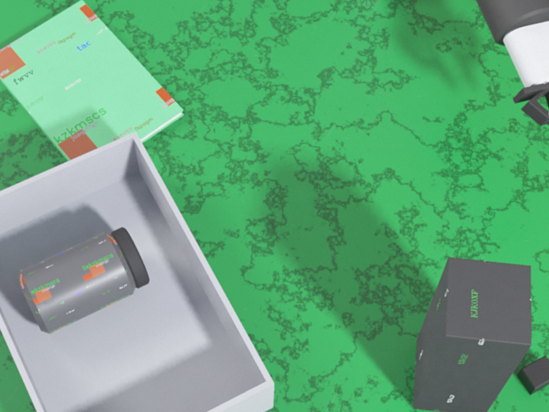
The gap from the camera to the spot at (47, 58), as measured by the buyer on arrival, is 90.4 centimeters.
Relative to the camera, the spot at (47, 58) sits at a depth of 90.4 centimeters.
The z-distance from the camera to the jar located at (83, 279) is 77.1 centimeters.
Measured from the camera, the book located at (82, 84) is 89.3 centimeters away.
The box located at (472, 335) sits 64.8 centimeters from the camera.
